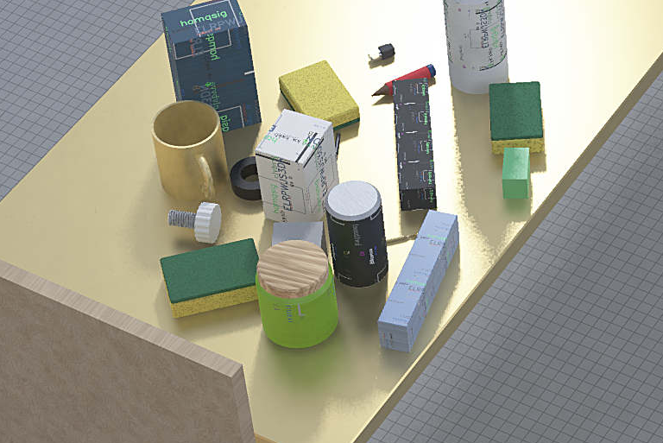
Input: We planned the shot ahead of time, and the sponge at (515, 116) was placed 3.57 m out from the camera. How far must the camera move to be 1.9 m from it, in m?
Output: 1.67
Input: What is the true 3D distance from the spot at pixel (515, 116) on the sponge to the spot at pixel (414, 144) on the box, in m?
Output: 0.13
